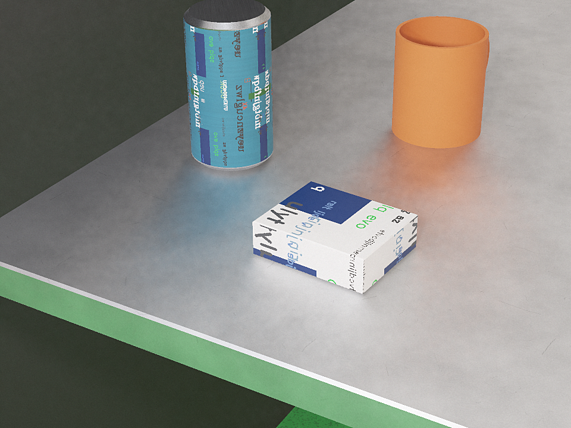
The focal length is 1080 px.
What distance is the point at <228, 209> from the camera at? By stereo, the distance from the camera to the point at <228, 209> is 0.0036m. I think there's been a mix-up: it looks like 0.797m, not 0.0036m.
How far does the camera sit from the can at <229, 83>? 0.809m
